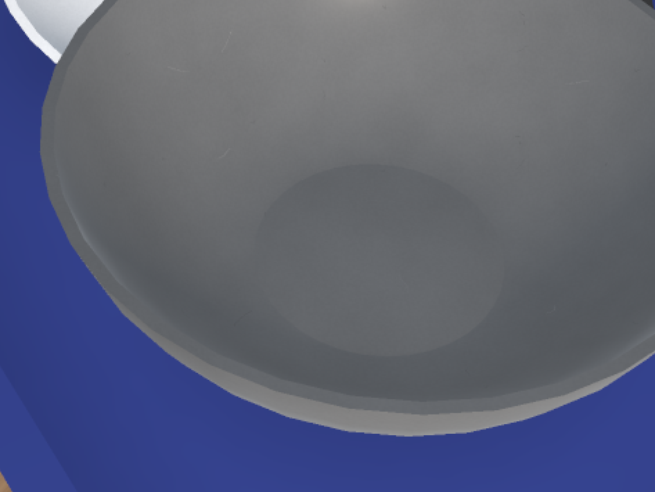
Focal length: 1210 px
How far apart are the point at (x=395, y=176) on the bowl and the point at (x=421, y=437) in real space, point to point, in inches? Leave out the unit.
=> 2.9
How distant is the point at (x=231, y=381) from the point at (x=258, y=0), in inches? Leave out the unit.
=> 5.3
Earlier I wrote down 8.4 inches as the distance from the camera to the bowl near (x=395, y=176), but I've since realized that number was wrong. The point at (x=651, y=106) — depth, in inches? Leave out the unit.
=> 12.4
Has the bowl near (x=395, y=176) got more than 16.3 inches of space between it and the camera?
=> Nope
